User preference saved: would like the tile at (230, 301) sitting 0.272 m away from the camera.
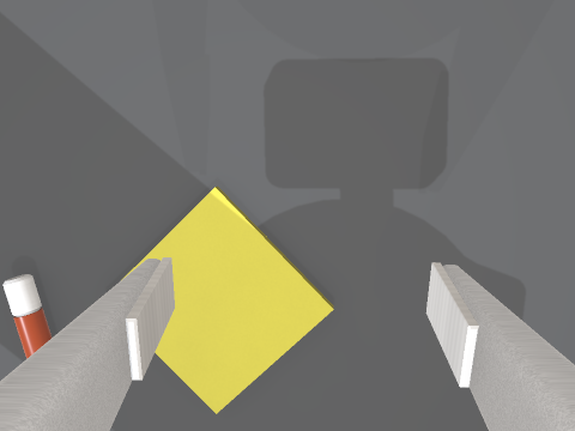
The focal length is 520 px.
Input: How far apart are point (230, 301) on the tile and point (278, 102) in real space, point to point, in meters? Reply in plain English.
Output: Around 0.066 m.
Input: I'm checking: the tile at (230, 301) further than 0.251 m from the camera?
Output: Nope
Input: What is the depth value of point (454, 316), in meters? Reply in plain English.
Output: It's 0.11 m away.
